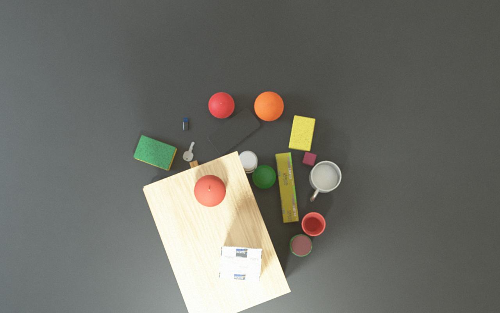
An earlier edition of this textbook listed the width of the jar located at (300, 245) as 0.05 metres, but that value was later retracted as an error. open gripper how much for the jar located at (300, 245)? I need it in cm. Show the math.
Distance ≈ 279.6 cm
Endpoints: (289, 245), (311, 245)
Span in pixels = 311 − 289 = 22 px
Focal length ≈ 1020 px
Actual span = distance × span in pixels ÷ focal length = 279.6 × 22 ÷ 1020 = 6.0 cm
